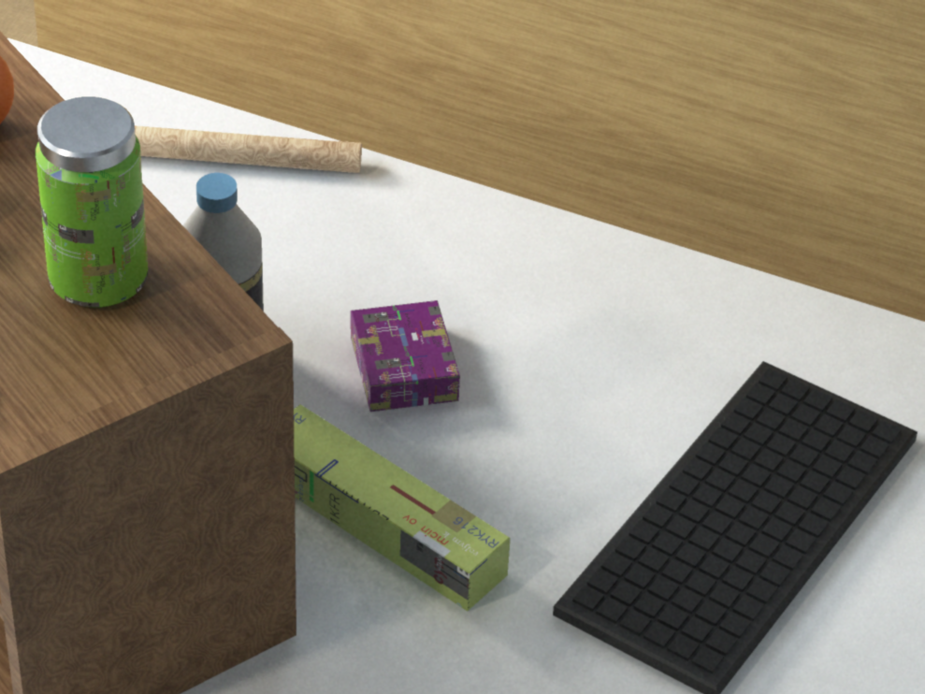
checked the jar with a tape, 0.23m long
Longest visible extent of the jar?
According to the information above, 0.23m.
